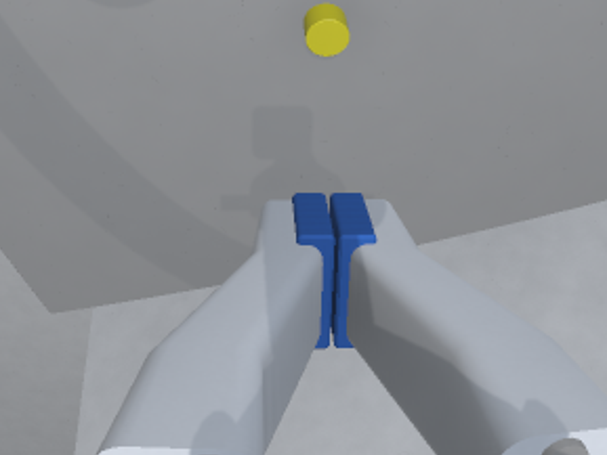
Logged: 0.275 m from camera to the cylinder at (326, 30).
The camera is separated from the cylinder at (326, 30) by 0.275 m.
